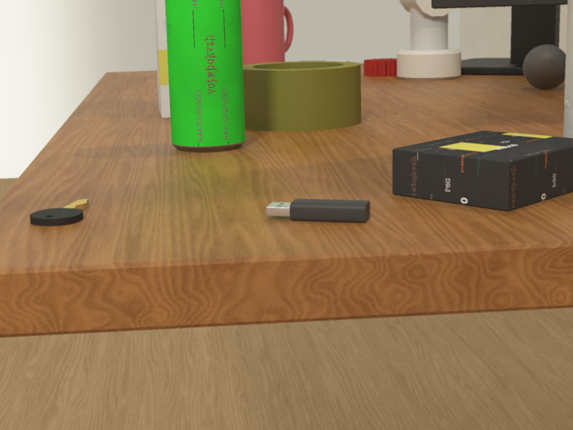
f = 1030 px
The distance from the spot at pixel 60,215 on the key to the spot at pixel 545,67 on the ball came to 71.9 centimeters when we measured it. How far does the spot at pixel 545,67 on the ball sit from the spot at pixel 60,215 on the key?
71.9 centimeters
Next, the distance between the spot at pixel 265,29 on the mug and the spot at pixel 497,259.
approximately 106.9 centimeters
